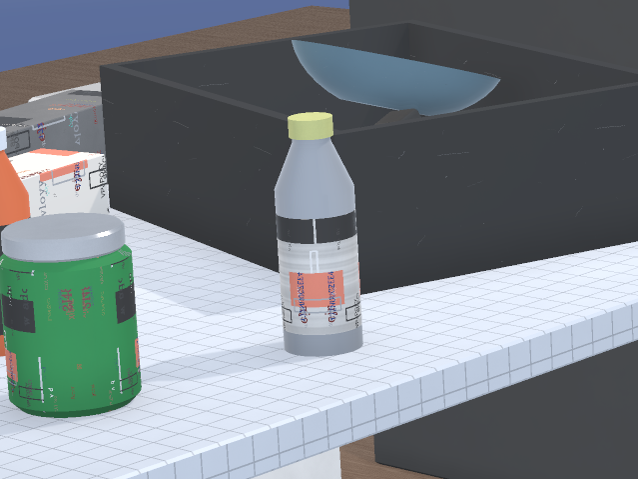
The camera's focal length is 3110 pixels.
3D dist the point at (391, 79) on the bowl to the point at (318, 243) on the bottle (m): 0.39
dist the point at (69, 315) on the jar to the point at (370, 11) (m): 2.4
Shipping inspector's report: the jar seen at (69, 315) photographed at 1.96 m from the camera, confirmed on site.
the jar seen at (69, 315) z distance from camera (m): 1.96
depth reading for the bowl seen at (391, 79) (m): 2.44
